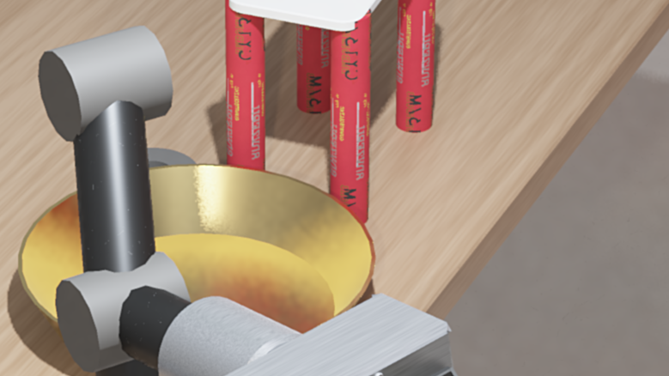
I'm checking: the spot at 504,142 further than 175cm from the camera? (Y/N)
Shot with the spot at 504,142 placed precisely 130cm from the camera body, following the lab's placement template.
N.
